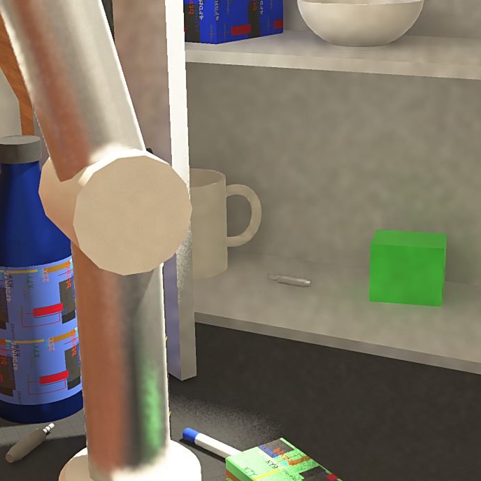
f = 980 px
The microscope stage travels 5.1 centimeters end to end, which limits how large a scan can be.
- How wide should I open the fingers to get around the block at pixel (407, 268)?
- 6.5 centimeters.
